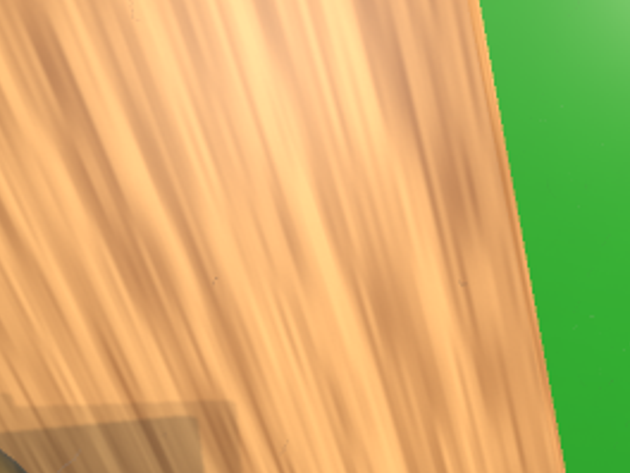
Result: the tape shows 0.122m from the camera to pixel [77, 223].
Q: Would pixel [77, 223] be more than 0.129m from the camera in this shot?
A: No.
